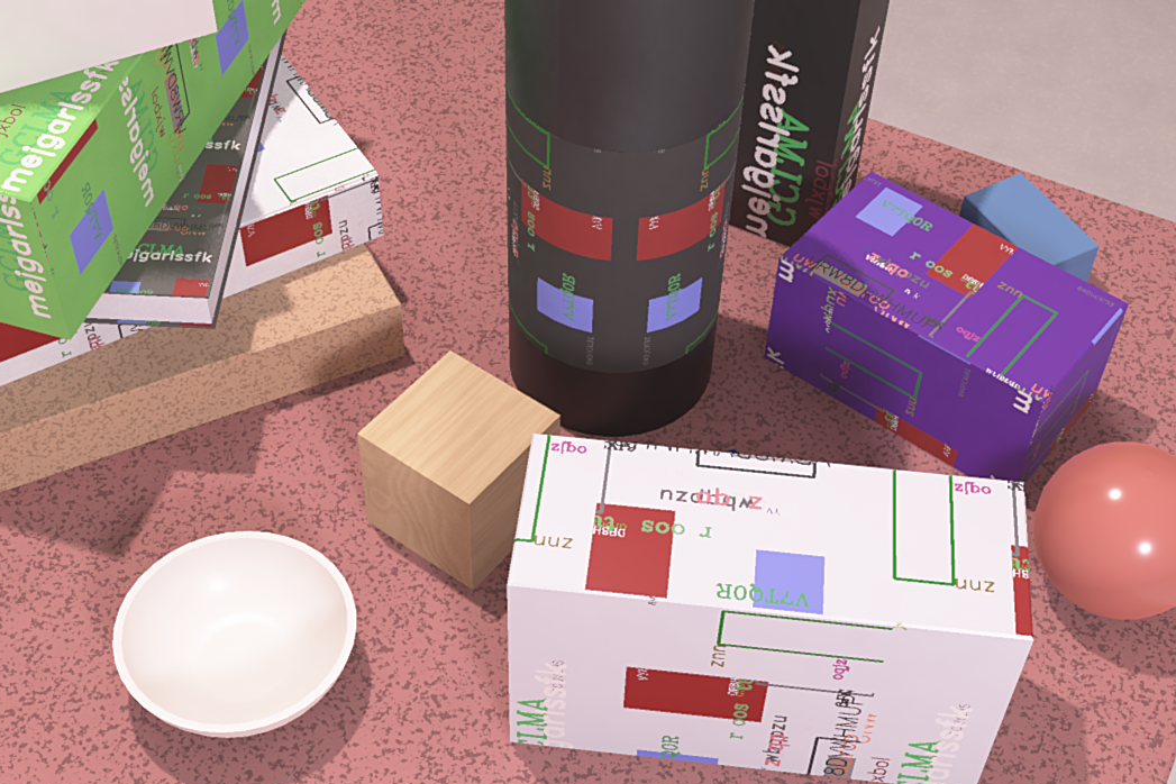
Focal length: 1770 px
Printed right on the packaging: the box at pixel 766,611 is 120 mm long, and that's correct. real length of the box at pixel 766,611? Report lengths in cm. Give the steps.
Physical size ≈ 12.0 cm (from the question)
There's nothing to calculate: the length is 12.0 cm.
